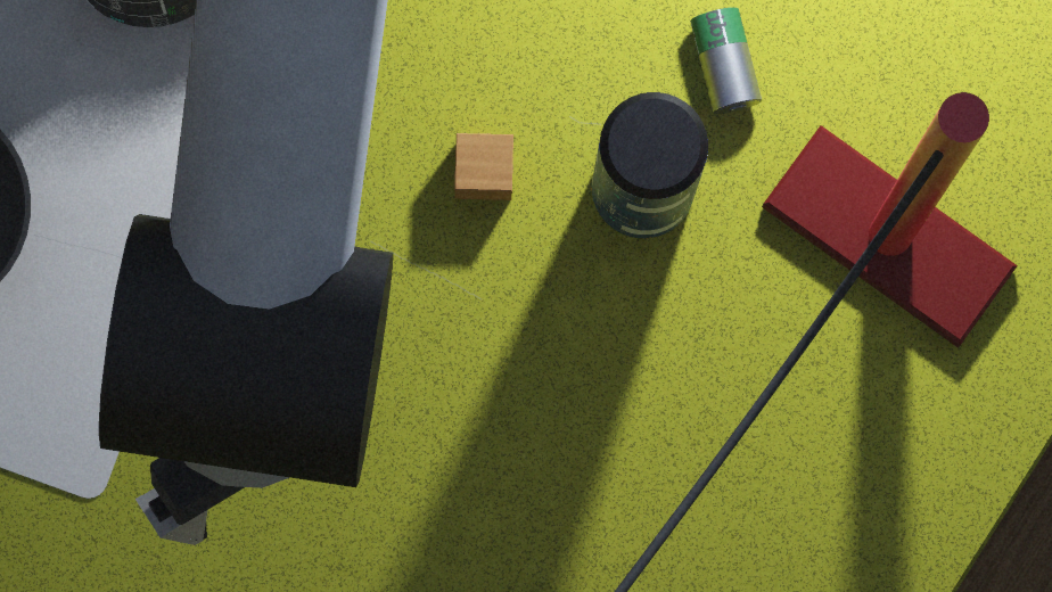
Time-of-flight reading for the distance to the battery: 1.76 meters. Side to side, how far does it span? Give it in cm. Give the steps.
Depth ≈ 176.0 cm (your figure)
Edges: (701, 66), (750, 54)
Size in the image = sqrt((750 - 701)^2 + (66 - 54)^2) = 50 px
Focal length ≈ 4510 px
Physical size = depth * size in the image / focal length = 176.0 * 50 / 4510 = 2.0 cm
